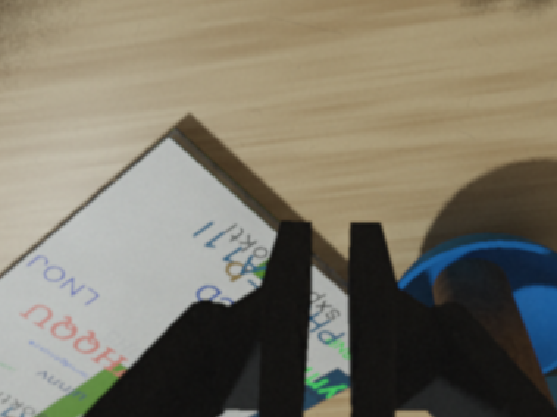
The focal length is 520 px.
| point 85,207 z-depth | 235 mm |
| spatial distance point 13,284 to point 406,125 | 196 mm |
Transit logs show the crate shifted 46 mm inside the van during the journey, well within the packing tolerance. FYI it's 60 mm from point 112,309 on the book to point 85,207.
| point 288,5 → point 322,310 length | 145 mm |
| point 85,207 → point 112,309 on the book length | 60 mm |
